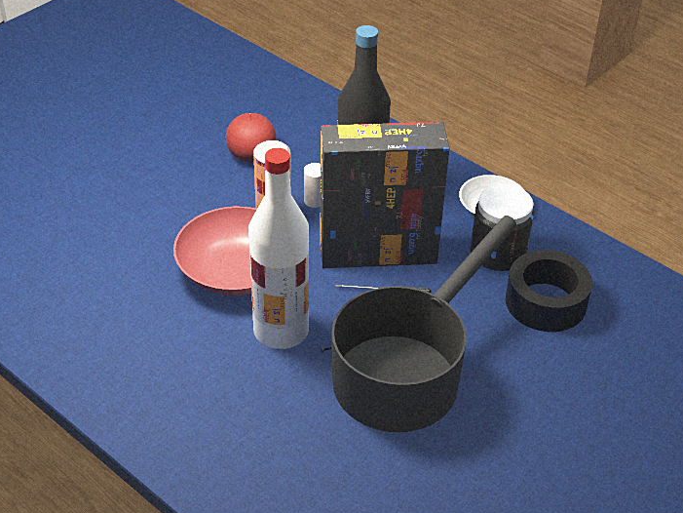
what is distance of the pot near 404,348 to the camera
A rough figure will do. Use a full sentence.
The pot near 404,348 has a depth from the camera of 1.6 m.
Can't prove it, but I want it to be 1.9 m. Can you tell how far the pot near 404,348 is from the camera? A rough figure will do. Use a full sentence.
The range from the camera to the pot near 404,348 is 1.6 m.
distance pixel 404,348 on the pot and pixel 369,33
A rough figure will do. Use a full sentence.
Taking depth into account, pixel 404,348 on the pot and pixel 369,33 are 0.4 m apart.
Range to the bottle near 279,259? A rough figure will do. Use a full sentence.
Measured from the camera, the bottle near 279,259 is 1.5 m away.
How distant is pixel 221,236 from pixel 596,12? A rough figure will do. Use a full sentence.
Measured point to point, pixel 596,12 and pixel 221,236 are 1.6 m apart.
